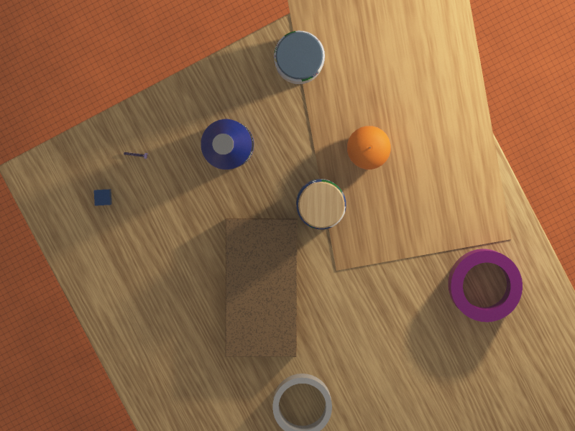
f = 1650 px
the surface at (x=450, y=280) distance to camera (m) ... 2.64
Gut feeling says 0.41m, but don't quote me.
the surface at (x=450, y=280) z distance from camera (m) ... 2.64
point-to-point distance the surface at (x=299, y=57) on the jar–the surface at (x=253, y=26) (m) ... 0.85
